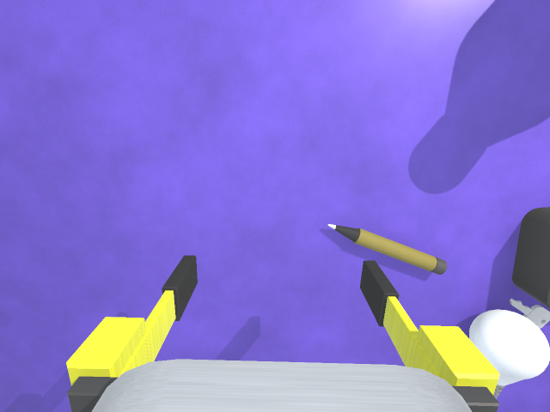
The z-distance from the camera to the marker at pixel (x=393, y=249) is 22.9 cm.
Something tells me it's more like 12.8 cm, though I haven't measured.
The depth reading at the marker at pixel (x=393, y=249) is 22.9 cm.
